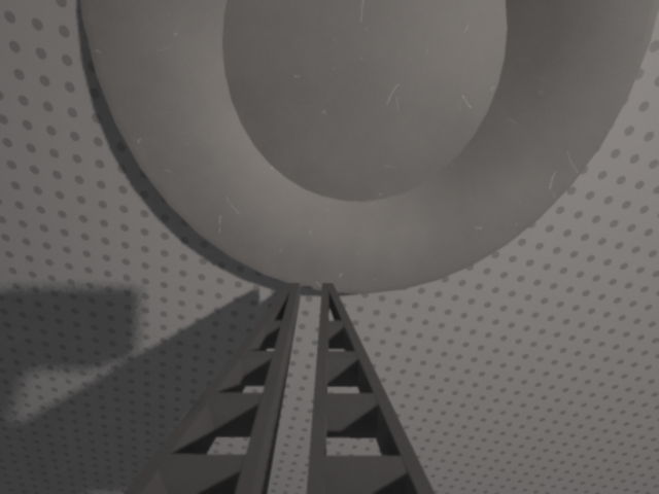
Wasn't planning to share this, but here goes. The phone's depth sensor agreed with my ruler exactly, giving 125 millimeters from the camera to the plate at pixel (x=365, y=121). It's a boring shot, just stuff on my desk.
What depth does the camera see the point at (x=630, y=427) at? 209 millimeters.
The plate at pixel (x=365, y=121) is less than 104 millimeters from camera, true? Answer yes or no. No.
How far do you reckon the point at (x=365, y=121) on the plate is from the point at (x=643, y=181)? 135 millimeters.
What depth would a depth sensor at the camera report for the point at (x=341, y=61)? 116 millimeters.
